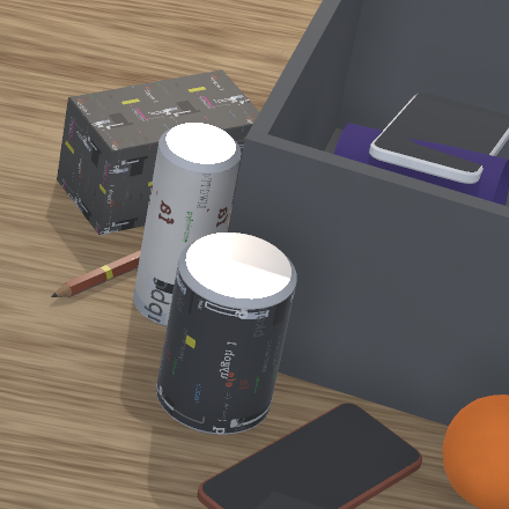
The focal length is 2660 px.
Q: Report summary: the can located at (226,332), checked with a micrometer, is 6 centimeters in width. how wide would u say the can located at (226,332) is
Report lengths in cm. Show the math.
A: Physical span = 6.0 cm (given)
There's nothing to calculate: the width is 6.0 cm.
